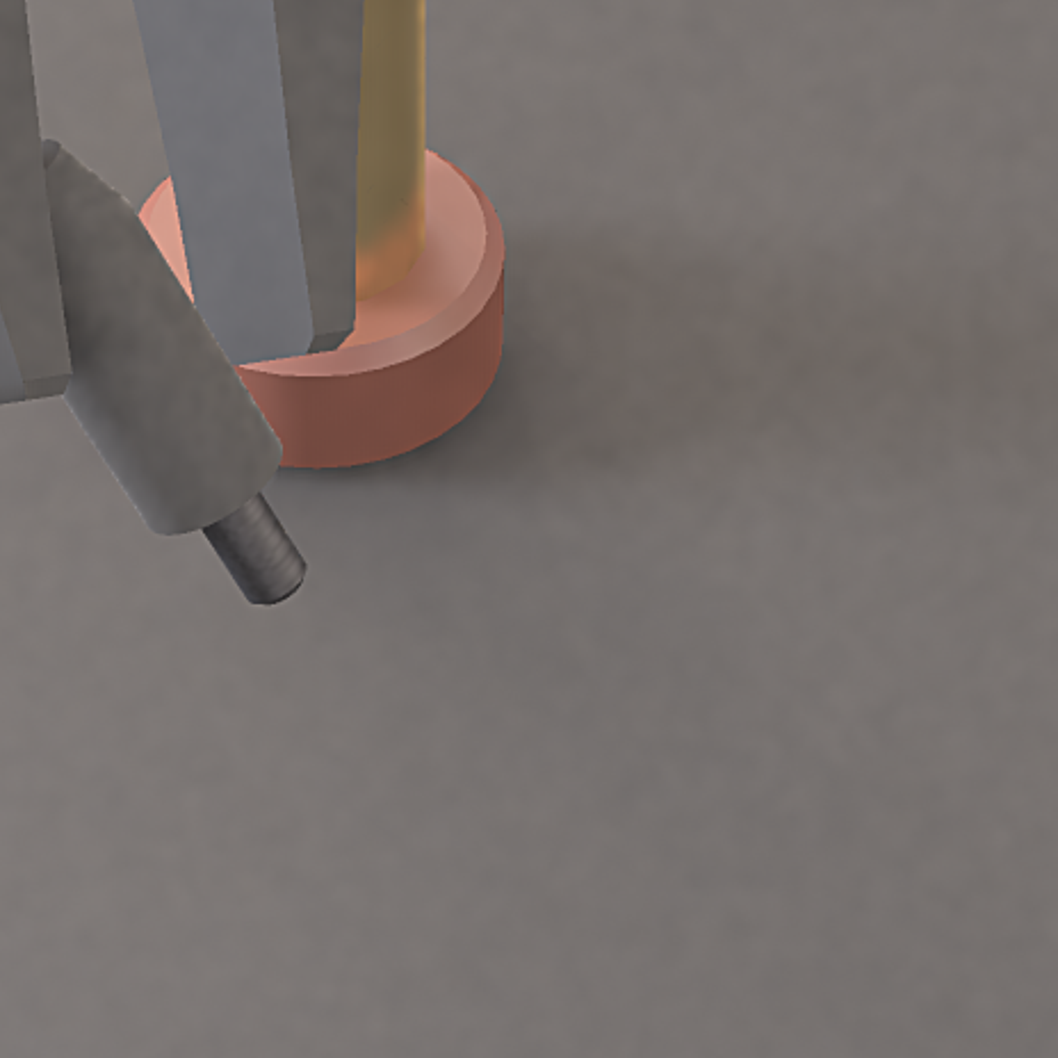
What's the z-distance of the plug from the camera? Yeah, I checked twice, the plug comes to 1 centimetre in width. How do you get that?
Actual size ≈ 1.0 cm (from the question)
Opposite edges: (80, 421), (213, 338)
Apparent size = √((213 − 80)² + (421 − 338)²) = 157 px
Focal length ≈ 3700 px
Distance from the camera = focal length × actual size / apparent size = 3700 × 1.0 / 157 = 23.6 cm
